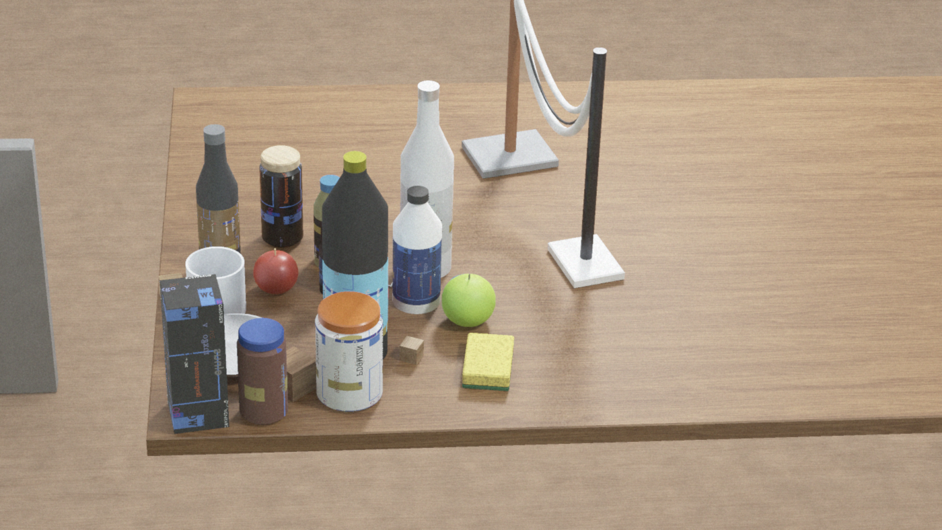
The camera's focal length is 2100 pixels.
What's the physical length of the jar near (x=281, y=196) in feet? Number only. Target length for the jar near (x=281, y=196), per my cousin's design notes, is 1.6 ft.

0.5

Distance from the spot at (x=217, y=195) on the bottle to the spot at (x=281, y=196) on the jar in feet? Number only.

0.4

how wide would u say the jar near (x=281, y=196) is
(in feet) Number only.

0.2

